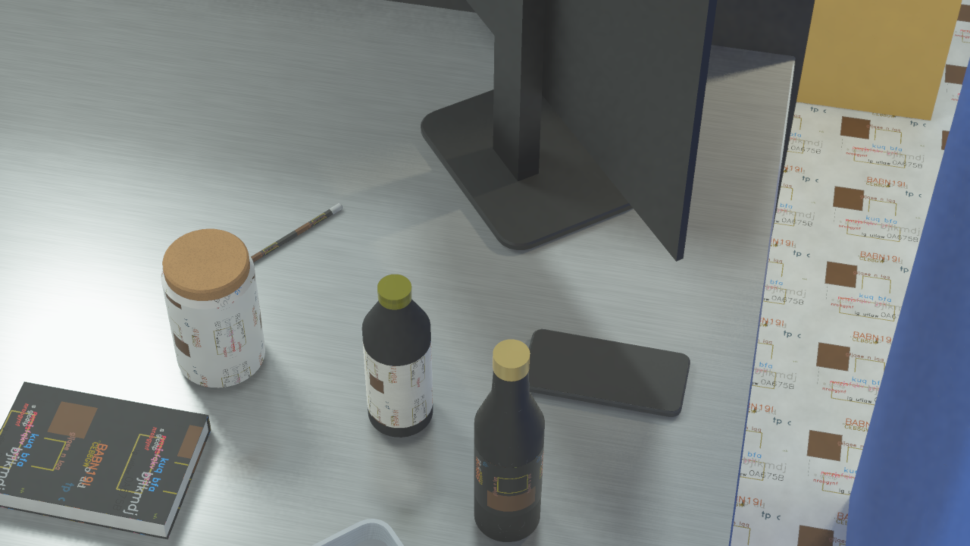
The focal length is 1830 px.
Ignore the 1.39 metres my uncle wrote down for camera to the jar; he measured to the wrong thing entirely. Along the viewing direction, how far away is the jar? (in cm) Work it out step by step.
Physical span ≈ 8.3 cm
Opposite edges: (167, 314), (258, 301)
Span in the image = √((258 - 167)² + (314 - 301)²) = 92 px
Depth = focal length × physical span / span in the image = 1830 × 8.3 / 92 = 165.1 cm
